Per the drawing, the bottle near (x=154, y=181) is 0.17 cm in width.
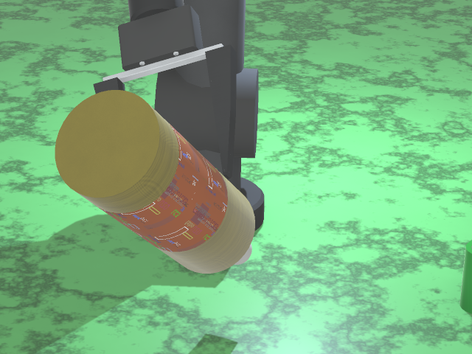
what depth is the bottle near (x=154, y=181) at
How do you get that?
0.17 cm can't be right, so I'll go by the picture.
Real span: about 8.5 cm
Opposite edges: (123, 224), (194, 148)
Span in pixels = sqrt((194 - 123)^2 + (224 - 148)^2) = 104 px
Focal length: about 1170 px
Distance = focal length * real span / span in pixels = 1170 * 8.5 / 104 = 95.6 cm
